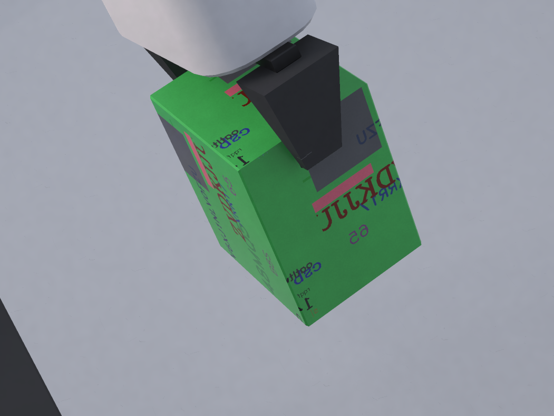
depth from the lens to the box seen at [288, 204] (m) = 0.57
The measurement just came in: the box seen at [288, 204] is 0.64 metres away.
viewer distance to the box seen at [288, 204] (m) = 0.64
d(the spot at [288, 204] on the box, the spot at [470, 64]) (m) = 2.64
